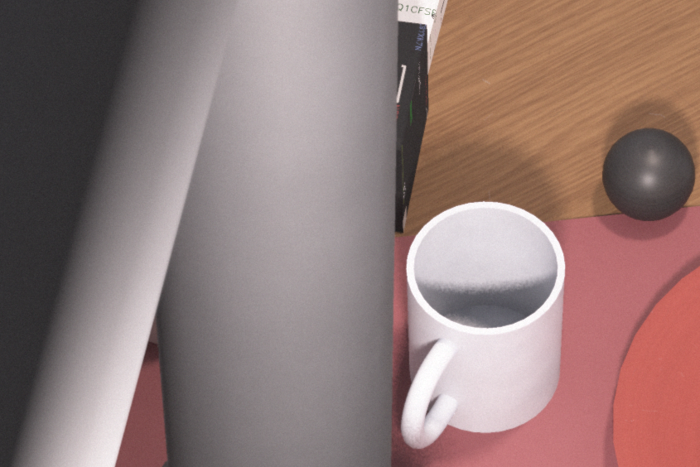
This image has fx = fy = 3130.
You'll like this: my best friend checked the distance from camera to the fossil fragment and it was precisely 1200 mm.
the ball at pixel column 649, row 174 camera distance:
1415 mm.
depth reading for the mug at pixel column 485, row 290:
1410 mm.
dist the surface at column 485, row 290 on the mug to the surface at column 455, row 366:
73 mm.
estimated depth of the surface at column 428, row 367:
1323 mm.
